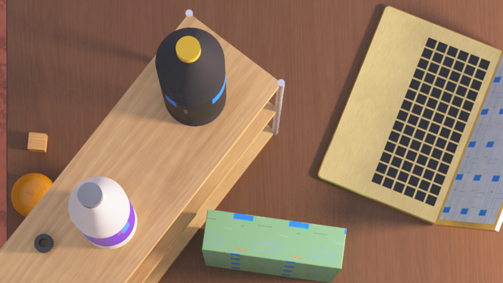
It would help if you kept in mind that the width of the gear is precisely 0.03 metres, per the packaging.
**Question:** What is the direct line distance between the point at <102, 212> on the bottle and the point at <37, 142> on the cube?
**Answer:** 0.75 metres

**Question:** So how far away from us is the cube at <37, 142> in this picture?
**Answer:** 2.95 metres

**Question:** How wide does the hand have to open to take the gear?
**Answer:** 0.03 metres

